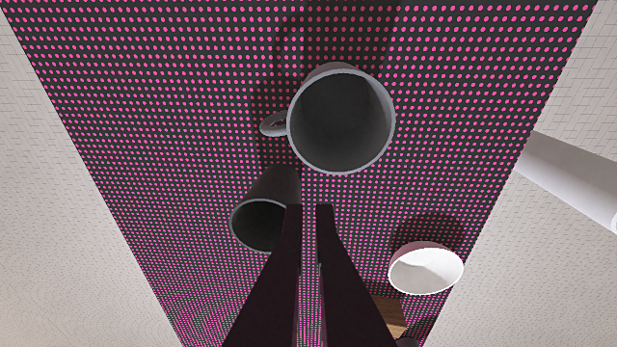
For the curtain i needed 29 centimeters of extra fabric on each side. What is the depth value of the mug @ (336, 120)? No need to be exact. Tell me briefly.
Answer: 29 centimeters or so.
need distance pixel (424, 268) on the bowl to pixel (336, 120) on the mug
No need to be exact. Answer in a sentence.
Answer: They're about 32 centimeters apart.
